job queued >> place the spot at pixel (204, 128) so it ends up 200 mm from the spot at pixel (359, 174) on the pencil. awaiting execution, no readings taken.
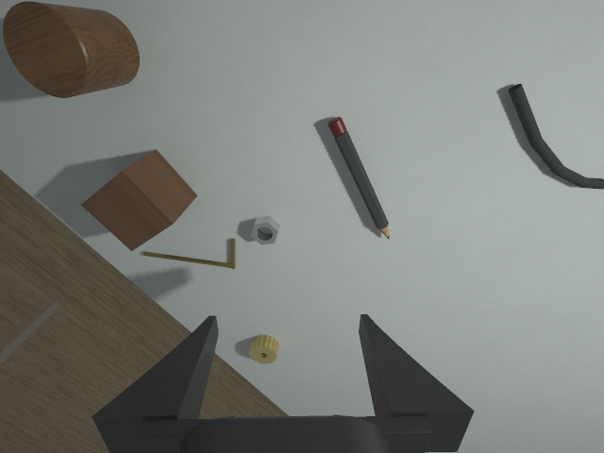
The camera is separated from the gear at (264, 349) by 307 mm.
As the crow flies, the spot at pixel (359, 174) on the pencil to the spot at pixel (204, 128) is 110 mm.
